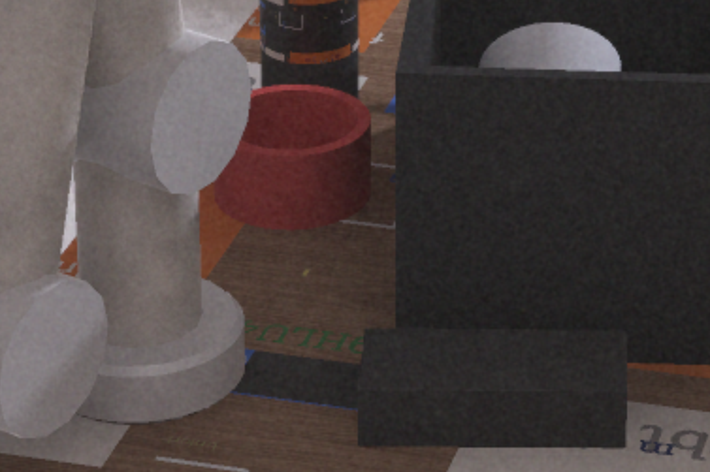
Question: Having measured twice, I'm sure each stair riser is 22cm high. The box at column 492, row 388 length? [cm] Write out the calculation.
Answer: Depth ≈ 163.6 cm
Edge pixels: (358, 387), (626, 387)
Size in pixels = 626 − 358 = 268 px
Focal length ≈ 3220 px
Actual size = depth × size in pixels ÷ focal length = 163.6 × 268 ÷ 3220 = 13.6 cm
